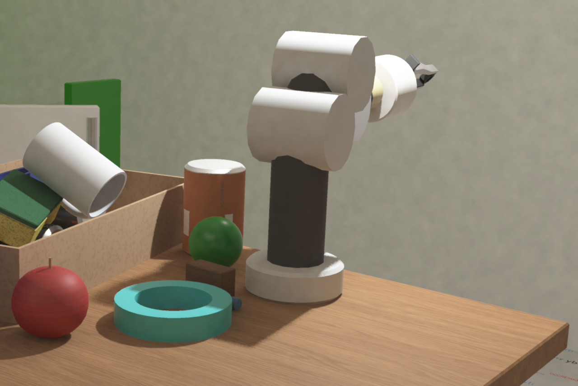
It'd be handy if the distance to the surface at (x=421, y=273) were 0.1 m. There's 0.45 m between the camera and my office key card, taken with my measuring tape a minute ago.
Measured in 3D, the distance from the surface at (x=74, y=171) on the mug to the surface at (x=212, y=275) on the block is 0.2 m.
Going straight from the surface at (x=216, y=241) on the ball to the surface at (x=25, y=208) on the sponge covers 0.21 m.
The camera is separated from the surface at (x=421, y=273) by 3.66 m.
